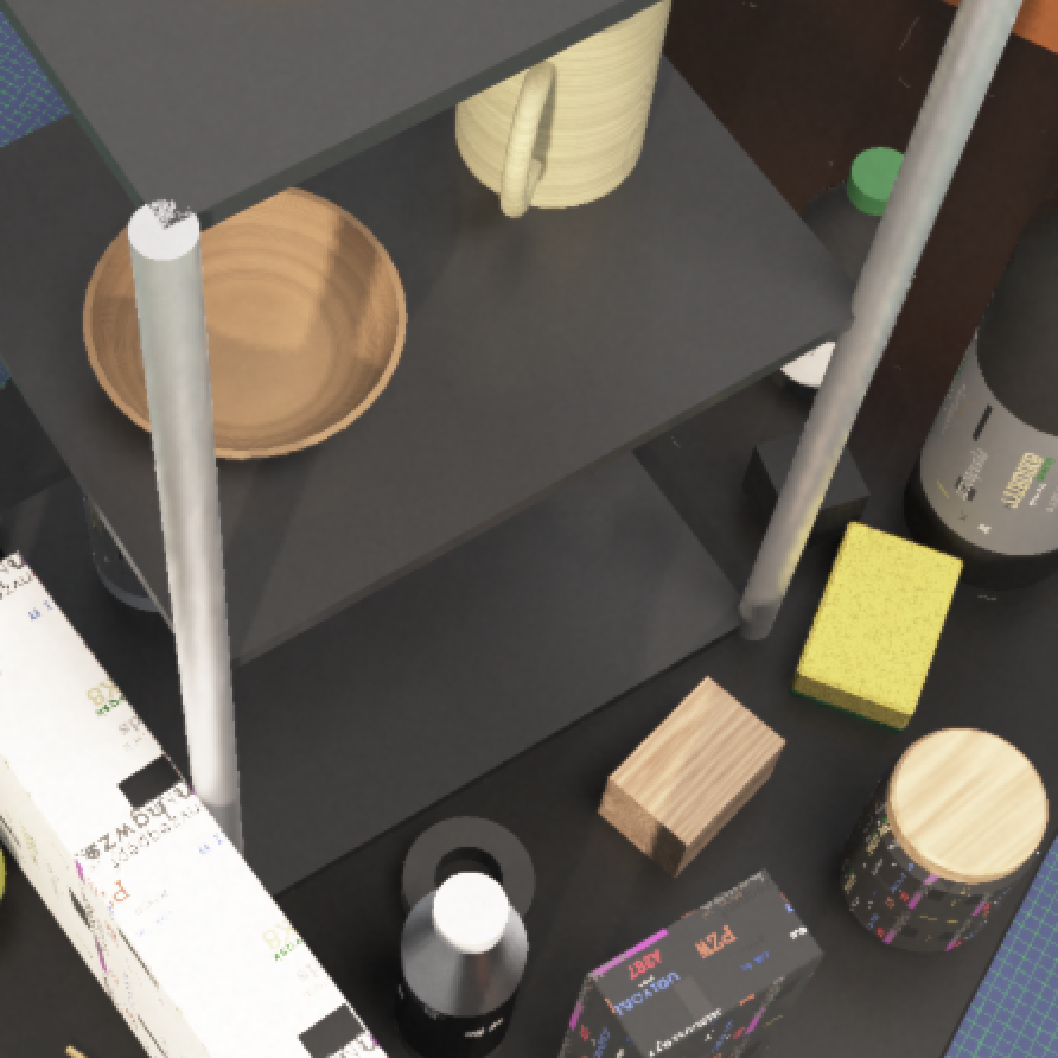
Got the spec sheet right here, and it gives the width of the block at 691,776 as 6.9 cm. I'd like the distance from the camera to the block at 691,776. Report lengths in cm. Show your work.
Physical size ≈ 6.9 cm (from the question)
Edges: (648, 736), (733, 815)
Apparent size = √((733 − 648)² + (815 − 736)²) = 116 px
Focal length ≈ 2470 px
Depth = focal length × physical size ÷ apparent size = 2470 × 6.9 ÷ 116 = 146.9 cm
